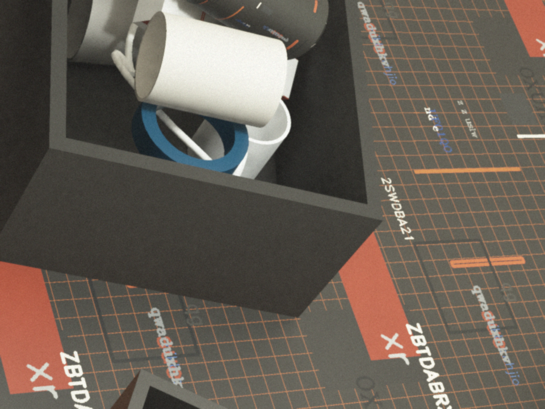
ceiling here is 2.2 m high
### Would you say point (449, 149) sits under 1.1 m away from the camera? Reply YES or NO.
NO.

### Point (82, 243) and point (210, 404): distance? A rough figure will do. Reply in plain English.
The 3D distance between point (82, 243) and point (210, 404) comes to 0.2 m.

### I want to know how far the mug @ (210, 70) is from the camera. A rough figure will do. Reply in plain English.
The depth of the mug @ (210, 70) is 1.4 m.

